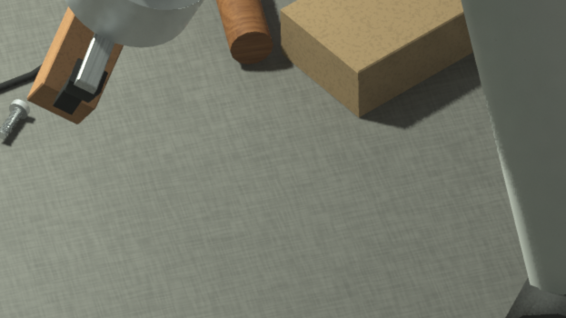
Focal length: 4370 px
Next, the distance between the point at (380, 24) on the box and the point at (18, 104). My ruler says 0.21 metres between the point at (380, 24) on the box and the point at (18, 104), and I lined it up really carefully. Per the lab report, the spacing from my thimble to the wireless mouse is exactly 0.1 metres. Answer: Straight line: 0.21 metres.
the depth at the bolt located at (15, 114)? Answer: 2.48 metres from the camera.
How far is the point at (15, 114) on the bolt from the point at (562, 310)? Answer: Straight line: 0.46 metres.
